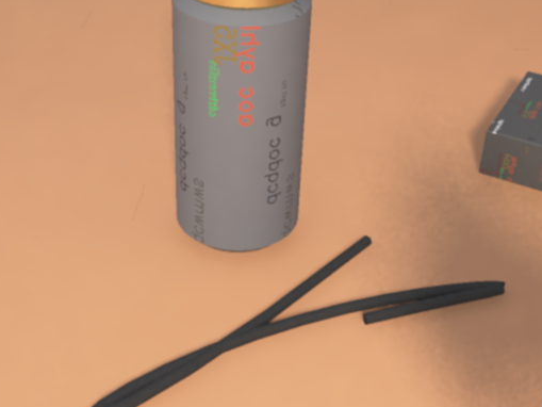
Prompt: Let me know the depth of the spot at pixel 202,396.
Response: 37.2 cm.

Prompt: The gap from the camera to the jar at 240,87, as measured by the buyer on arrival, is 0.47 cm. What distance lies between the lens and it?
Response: Roughly 39.3 cm. The 0.47 cm figure must have the wrong number or unit.

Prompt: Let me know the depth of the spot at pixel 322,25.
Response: 67.3 cm.

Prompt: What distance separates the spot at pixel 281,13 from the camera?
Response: 38.2 cm.

